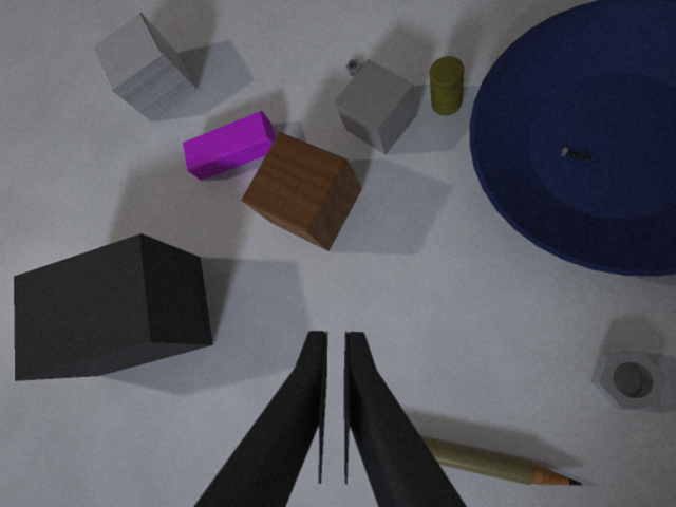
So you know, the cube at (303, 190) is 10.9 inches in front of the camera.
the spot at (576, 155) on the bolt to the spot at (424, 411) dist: 7.8 inches.
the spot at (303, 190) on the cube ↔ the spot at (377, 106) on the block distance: 3.2 inches.
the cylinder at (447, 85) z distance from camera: 11.3 inches.
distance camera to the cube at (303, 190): 10.9 inches.
